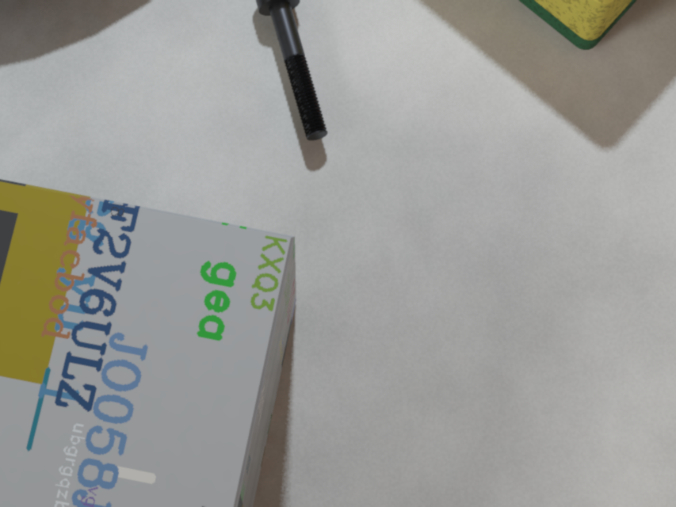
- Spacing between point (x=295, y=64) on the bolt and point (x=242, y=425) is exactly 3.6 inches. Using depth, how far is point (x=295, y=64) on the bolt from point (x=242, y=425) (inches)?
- I get 3.6 inches.
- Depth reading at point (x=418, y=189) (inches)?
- 14.2 inches.
